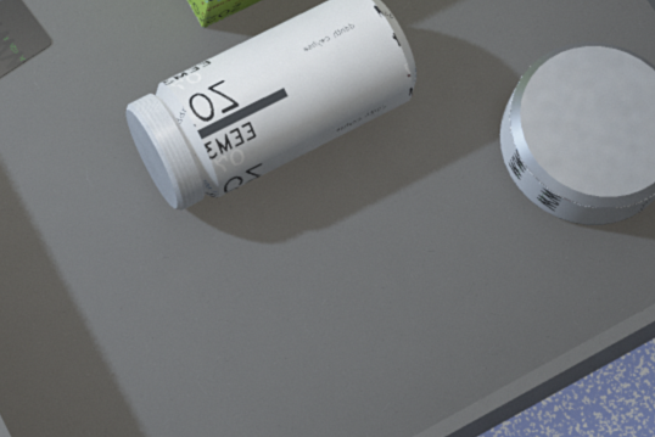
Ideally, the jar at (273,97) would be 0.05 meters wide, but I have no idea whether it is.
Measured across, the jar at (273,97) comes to 0.06 meters.
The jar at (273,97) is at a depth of 0.83 meters.
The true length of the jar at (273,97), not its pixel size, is 0.14 meters.
